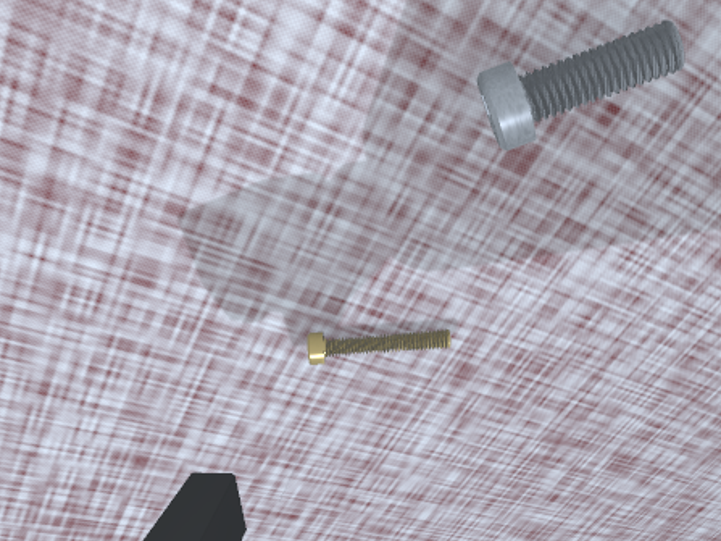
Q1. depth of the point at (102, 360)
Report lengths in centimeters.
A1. 17.3

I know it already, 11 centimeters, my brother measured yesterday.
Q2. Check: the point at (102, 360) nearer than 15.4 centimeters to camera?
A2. Yes.

